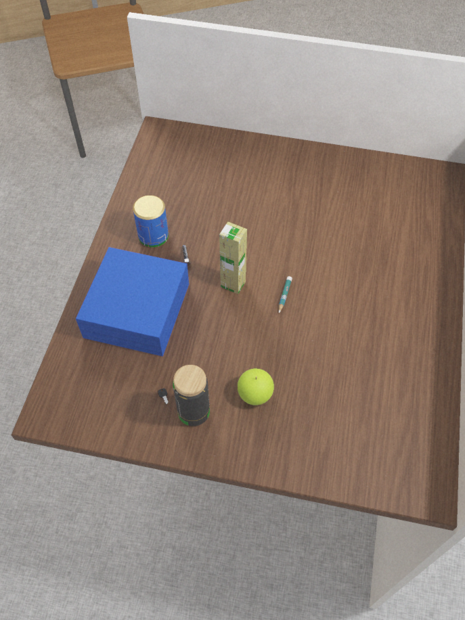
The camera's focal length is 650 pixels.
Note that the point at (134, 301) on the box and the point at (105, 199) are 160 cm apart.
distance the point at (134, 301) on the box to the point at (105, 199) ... 160 cm
